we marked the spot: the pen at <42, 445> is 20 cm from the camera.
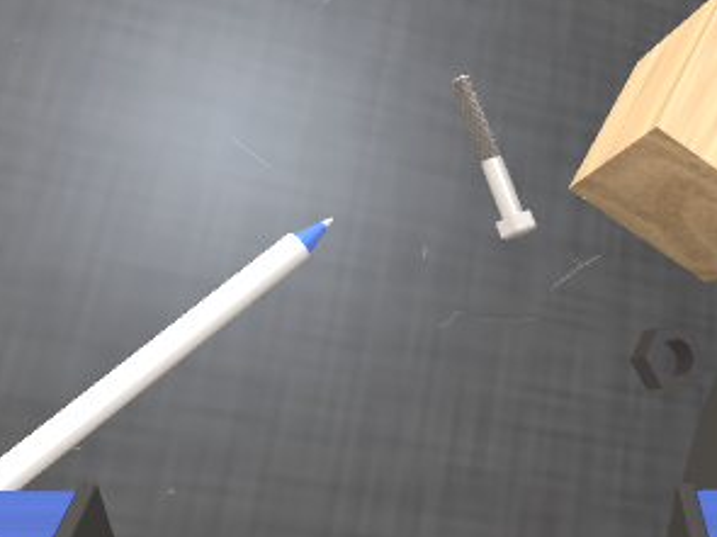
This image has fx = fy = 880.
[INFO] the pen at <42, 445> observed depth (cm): 20
